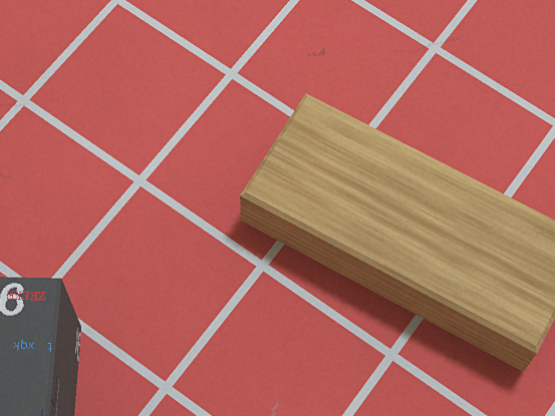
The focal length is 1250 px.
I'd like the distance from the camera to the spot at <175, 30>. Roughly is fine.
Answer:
35 cm
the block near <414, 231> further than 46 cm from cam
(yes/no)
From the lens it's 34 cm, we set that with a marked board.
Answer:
no
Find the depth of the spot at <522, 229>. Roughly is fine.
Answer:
34 cm
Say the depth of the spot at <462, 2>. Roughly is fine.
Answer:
39 cm
